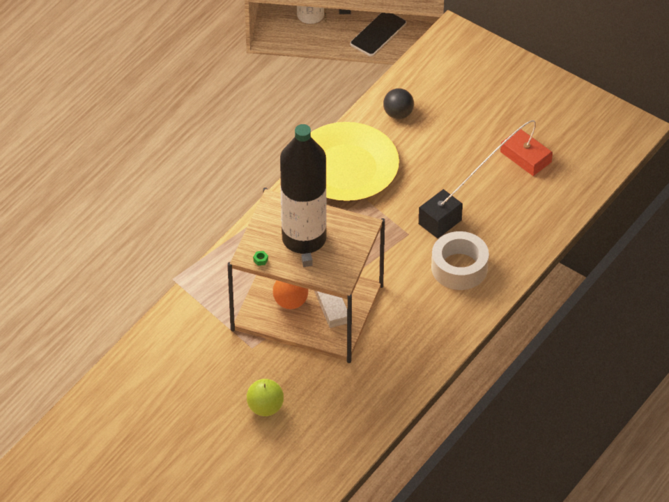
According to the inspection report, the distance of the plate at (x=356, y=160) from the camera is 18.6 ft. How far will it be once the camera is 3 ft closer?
That would be 15.6 ft.

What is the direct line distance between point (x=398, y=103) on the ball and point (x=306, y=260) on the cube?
Straight line: 2.1 ft.

